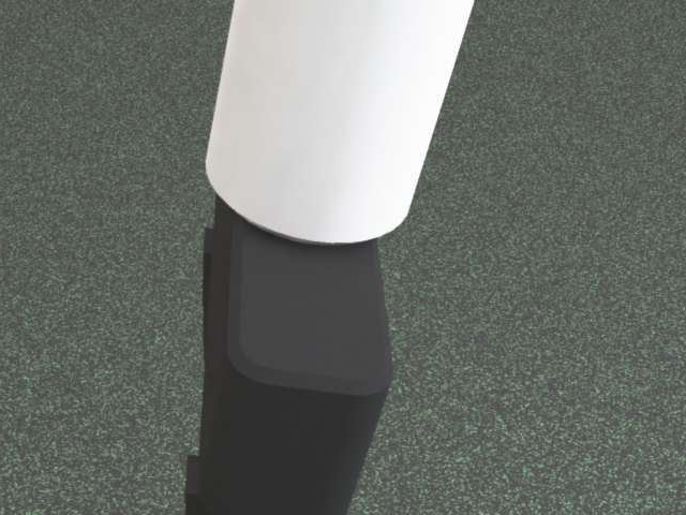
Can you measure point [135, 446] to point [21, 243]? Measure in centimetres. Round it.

That's roughly 52 centimetres.

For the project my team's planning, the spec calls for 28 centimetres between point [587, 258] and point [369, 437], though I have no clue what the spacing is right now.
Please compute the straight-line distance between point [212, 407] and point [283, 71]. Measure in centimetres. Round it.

About 6 centimetres, straight-line.

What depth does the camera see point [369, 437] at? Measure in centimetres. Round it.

Its depth is about 21 centimetres.

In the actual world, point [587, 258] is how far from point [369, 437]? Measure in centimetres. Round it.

Around 121 centimetres, point to point.

